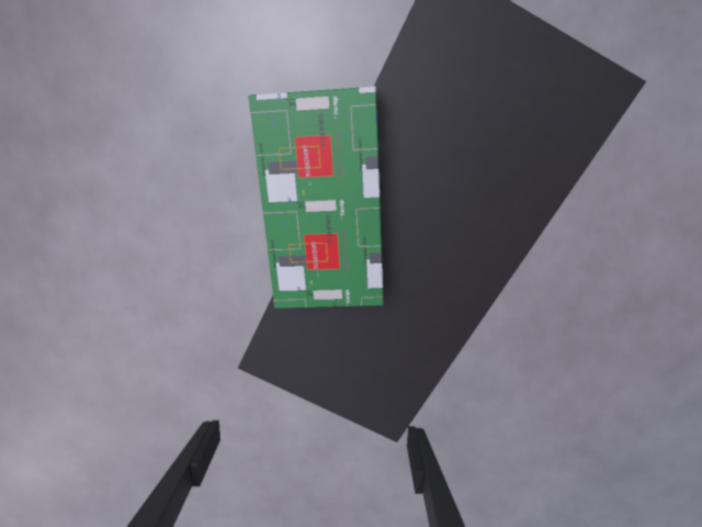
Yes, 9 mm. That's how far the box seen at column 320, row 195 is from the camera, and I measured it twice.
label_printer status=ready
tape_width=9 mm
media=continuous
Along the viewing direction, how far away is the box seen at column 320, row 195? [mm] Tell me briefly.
That 9 mm doesn't fit this picture. I'd estimate 352 mm.
